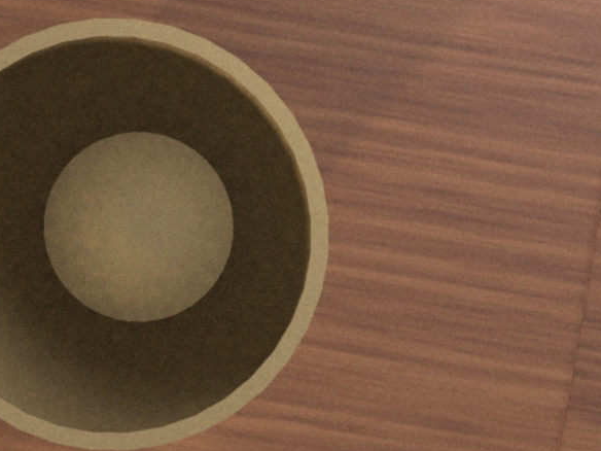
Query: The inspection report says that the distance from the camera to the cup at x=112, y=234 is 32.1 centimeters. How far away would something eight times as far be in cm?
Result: 256.8
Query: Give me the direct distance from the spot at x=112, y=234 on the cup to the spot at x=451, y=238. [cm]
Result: 8.5
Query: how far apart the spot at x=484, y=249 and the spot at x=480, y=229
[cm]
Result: 0.5
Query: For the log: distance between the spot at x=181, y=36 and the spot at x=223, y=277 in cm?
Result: 9.9
